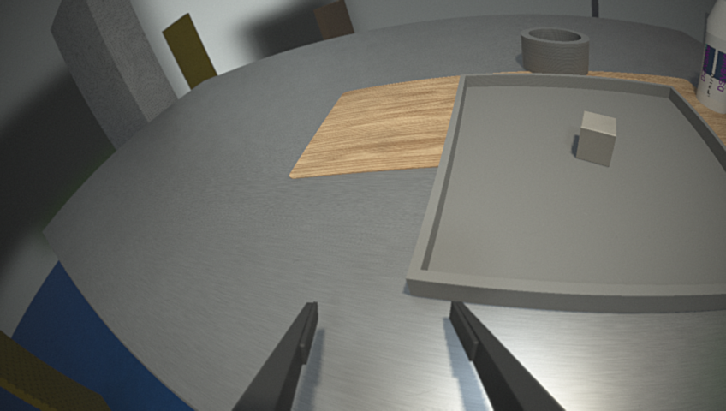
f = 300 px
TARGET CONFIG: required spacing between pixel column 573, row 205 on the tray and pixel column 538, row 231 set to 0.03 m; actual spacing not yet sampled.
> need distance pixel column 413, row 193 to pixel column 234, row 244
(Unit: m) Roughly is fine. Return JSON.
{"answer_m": 0.16}
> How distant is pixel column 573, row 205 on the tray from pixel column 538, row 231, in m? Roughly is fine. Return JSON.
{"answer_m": 0.04}
